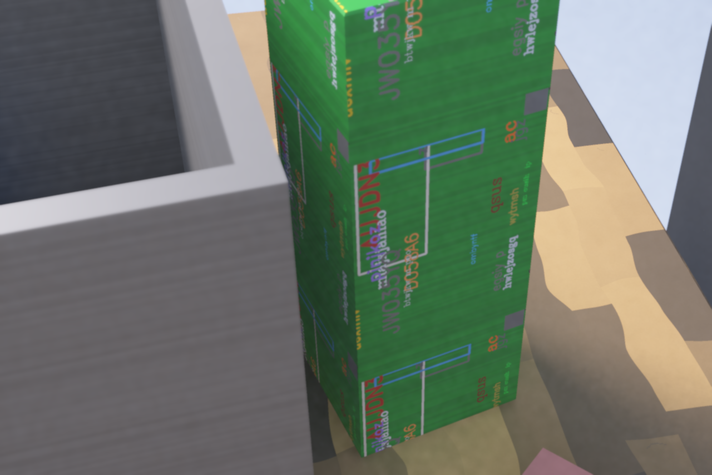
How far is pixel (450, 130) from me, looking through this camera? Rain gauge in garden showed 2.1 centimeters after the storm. 33.7 centimeters
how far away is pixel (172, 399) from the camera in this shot 23.8 centimeters
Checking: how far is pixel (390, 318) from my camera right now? 38 centimeters
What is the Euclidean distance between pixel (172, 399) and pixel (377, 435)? 19.5 centimeters
